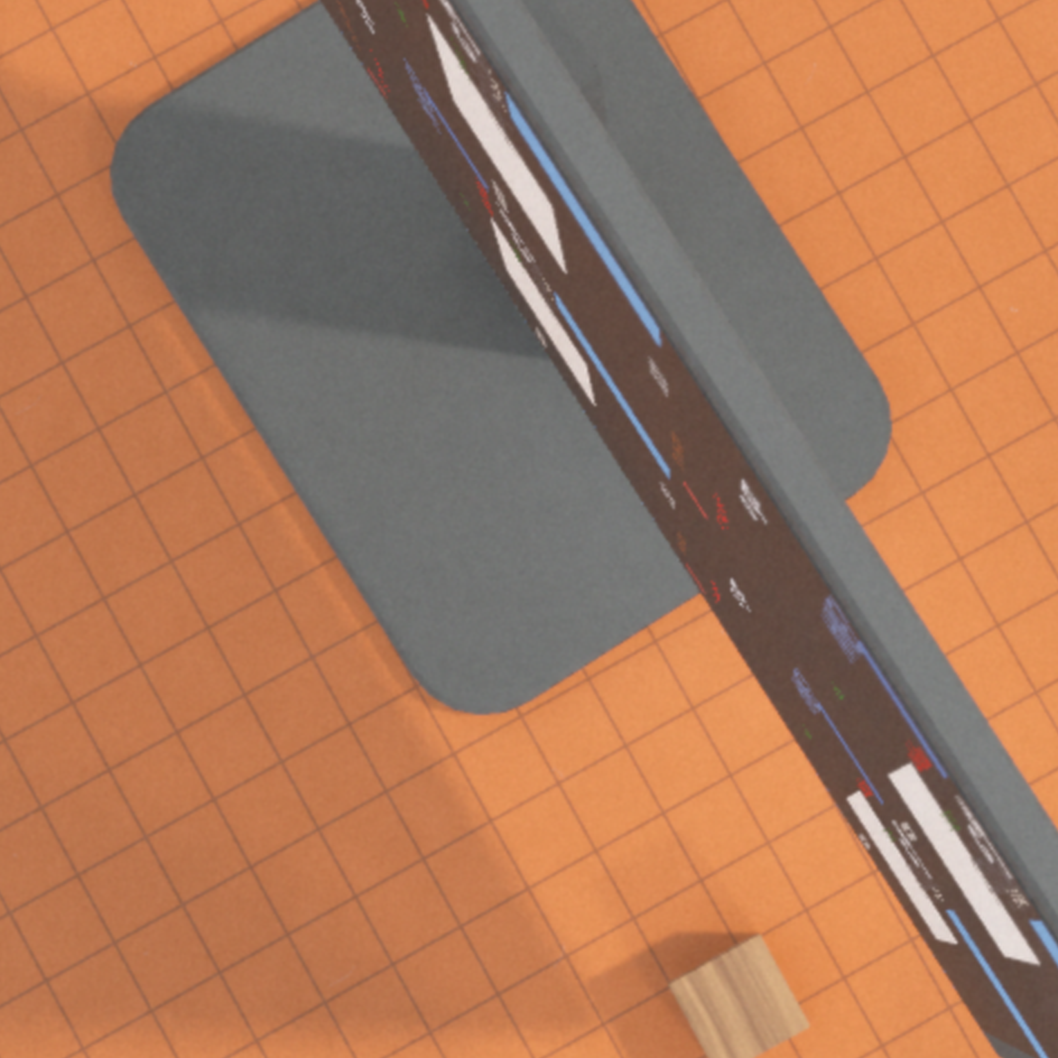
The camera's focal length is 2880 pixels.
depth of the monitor That's 88.3 centimetres.
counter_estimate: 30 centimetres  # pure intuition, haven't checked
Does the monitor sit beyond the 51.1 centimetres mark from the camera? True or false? true
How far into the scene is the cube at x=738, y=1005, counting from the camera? It's about 85.1 centimetres away.
